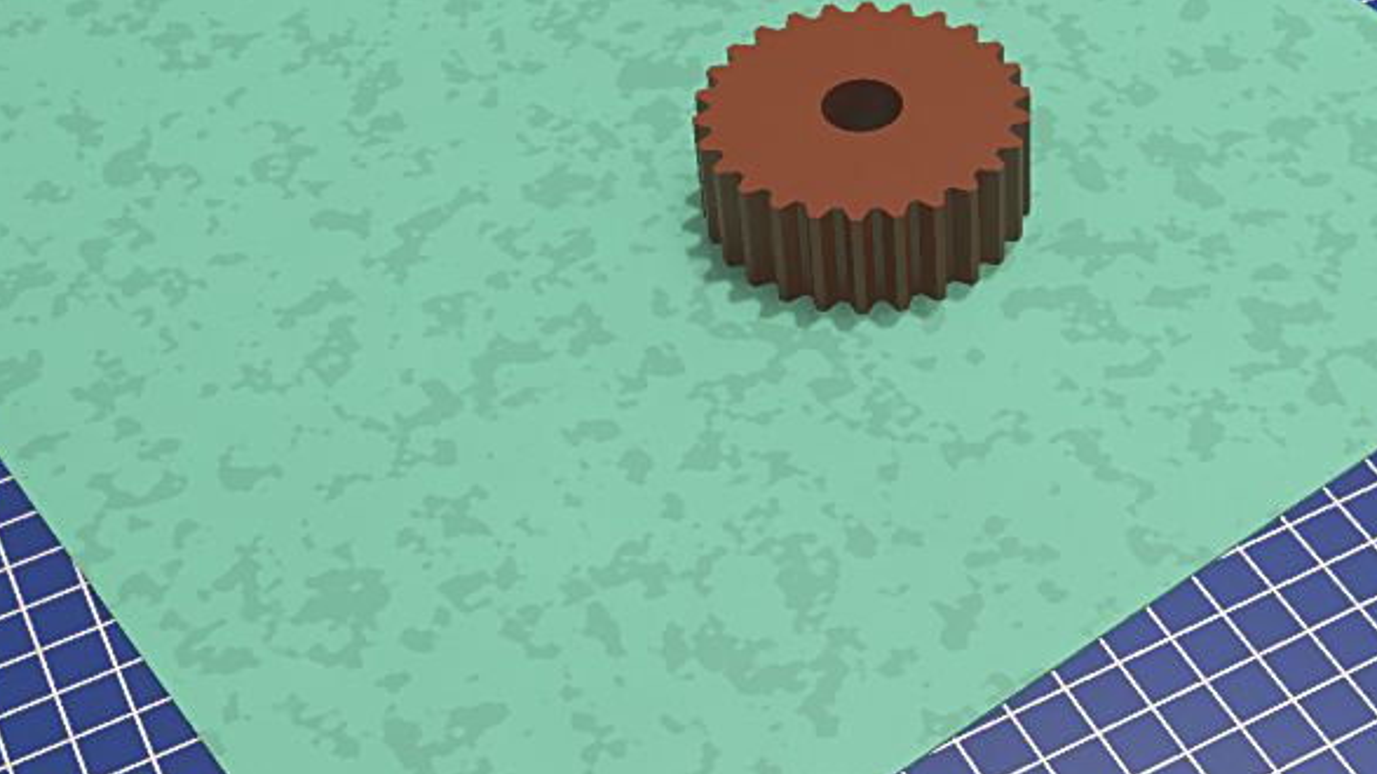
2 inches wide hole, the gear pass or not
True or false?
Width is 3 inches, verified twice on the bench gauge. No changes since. false
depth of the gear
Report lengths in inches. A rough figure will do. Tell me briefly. The depth is 22 inches.
